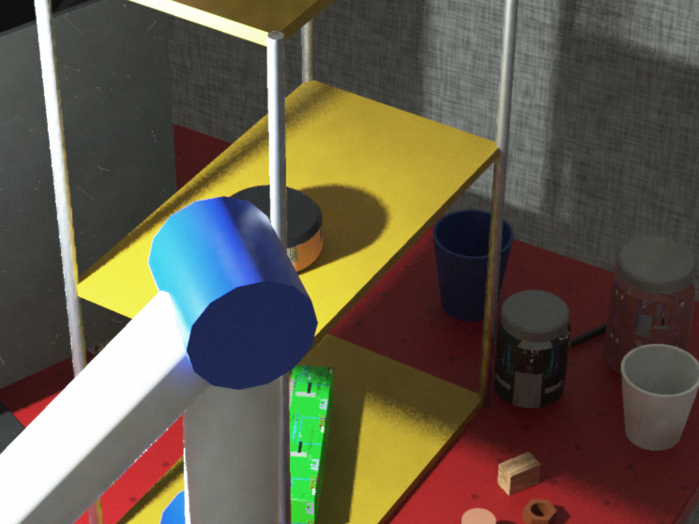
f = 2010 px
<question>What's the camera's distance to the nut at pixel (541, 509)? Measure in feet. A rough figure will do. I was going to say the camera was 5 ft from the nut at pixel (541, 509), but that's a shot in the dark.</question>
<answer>About 6 ft</answer>
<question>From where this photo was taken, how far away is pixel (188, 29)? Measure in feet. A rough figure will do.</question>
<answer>About 8 ft</answer>
